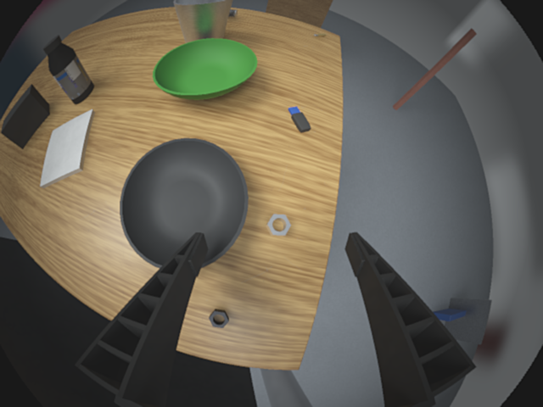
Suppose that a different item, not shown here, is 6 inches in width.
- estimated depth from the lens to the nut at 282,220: 7 inches
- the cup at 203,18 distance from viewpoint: 6 inches
